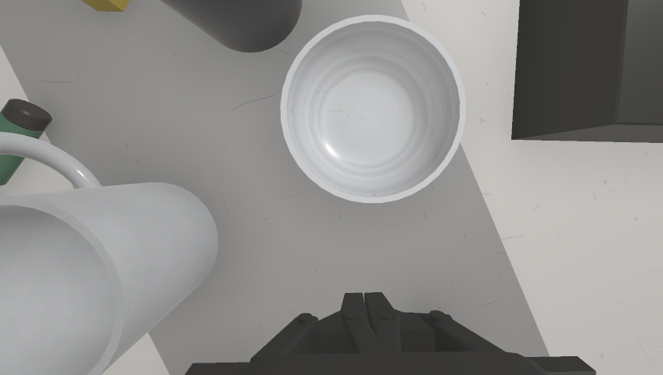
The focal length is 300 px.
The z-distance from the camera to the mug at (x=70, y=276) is 157 mm.
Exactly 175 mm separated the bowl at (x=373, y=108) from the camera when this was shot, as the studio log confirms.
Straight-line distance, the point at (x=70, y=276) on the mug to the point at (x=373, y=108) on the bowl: 185 mm.
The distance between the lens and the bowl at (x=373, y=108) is 175 mm.
